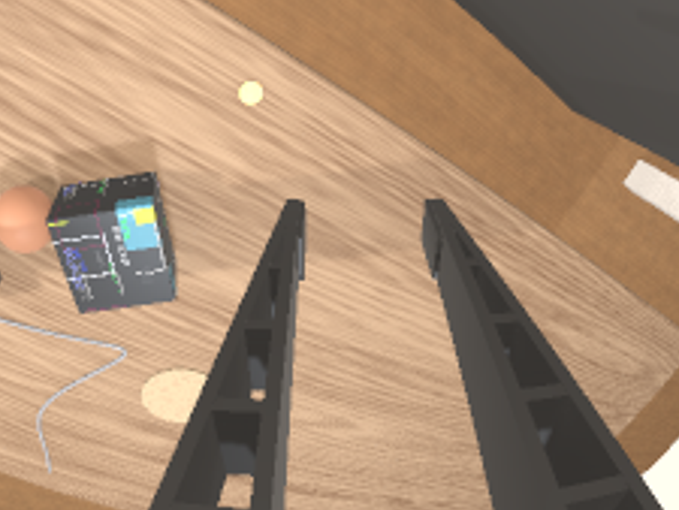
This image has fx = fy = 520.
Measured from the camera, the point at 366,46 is 46.3 inches away.
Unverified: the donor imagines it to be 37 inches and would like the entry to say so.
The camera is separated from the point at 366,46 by 46.3 inches.
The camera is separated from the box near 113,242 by 14.8 inches.
